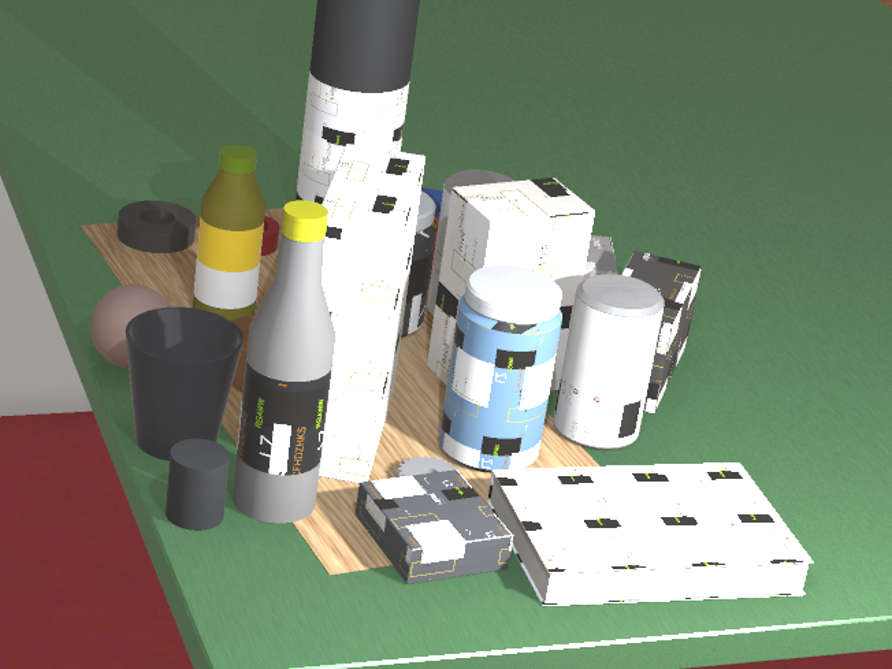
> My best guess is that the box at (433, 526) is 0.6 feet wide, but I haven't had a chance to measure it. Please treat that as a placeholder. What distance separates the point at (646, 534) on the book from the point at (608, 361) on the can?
0.5 feet
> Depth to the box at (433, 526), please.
4.9 feet
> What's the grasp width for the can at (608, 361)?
0.2 feet
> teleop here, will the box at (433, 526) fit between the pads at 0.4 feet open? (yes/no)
yes
